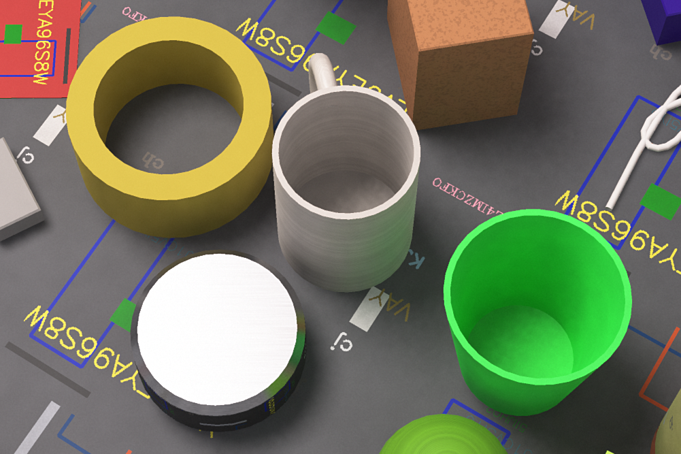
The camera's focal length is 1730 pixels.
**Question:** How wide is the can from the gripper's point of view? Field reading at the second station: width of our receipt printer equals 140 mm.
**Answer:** roughly 84 mm

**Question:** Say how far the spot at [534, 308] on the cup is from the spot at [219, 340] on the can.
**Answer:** roughly 161 mm

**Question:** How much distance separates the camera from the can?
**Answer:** roughly 833 mm

